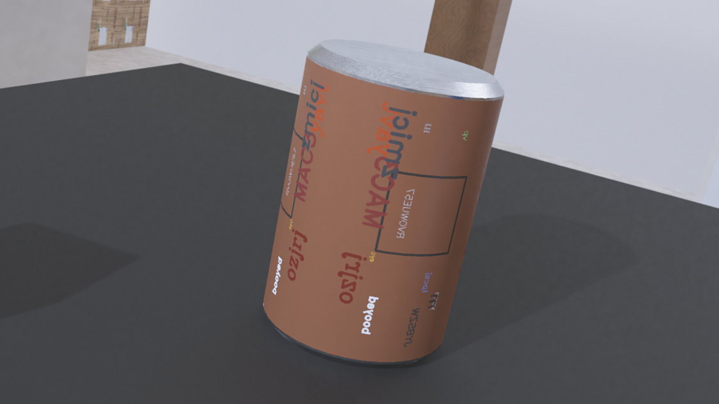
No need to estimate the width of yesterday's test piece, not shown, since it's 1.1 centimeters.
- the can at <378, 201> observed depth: 29 centimeters
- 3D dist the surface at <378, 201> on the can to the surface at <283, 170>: 25.2 centimeters
